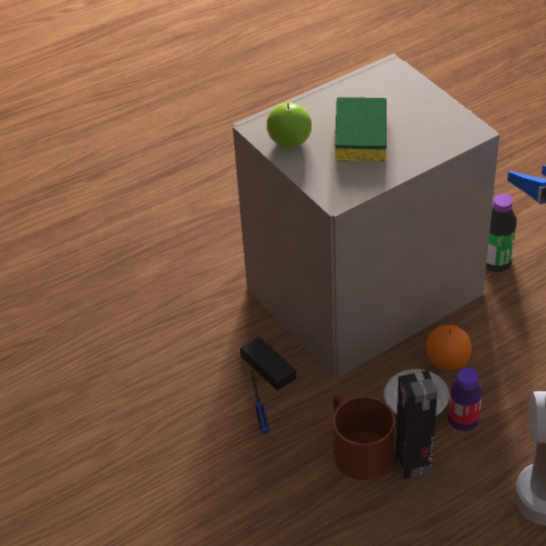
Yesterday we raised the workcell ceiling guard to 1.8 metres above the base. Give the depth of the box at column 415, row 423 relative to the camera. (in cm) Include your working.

Actual span: about 5.1 cm
Edge pixels: (397, 424), (435, 425)
Apparent span = sqrt((435 - 397)^2 + (425 - 424)^2) = 38 px
Focal length: about 1260 px
Depth = focal length * actual span / apparent span = 1260 * 5.1 / 38 = 169.1 cm
